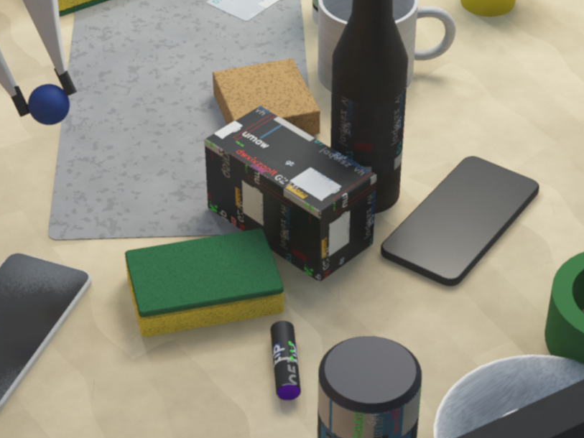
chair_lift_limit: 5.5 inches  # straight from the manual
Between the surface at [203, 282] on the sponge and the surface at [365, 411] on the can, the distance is 10 inches.
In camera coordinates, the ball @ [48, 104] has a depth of 44 inches.
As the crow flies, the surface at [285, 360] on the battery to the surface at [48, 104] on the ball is 10.6 inches.
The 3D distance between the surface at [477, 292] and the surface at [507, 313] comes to 1.2 inches.
